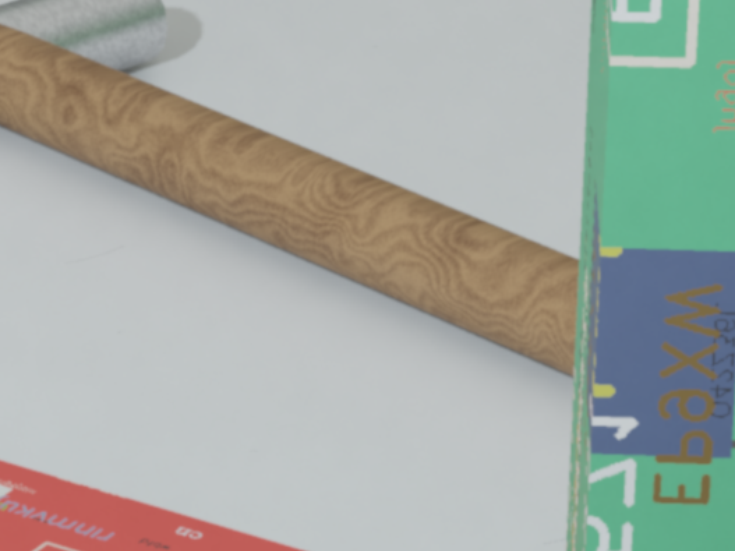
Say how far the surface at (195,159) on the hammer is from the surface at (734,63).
0.347 m
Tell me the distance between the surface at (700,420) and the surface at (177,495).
0.213 m
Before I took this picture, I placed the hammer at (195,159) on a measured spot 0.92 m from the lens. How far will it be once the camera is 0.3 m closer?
0.62 m
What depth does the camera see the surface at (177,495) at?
0.803 m
